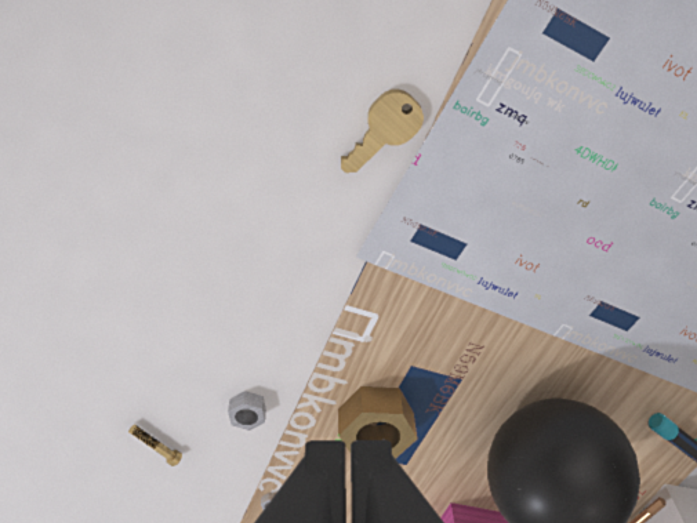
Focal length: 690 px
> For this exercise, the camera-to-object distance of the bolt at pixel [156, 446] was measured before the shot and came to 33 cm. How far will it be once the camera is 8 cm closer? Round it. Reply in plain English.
It works out to 25 cm.
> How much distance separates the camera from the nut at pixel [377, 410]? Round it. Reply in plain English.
That's 30 cm.
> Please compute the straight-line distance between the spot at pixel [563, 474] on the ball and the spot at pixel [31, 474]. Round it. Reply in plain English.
Straight line: 26 cm.
